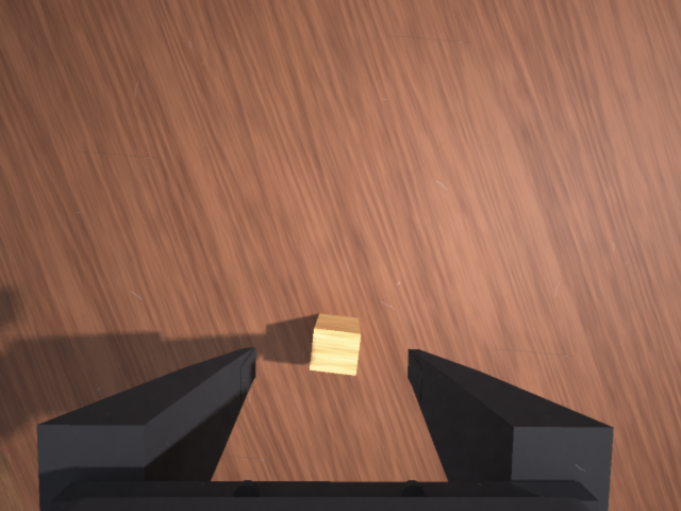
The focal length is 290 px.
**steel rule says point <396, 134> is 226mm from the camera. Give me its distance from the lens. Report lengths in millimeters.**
Point <396, 134> is at a depth of 226mm.

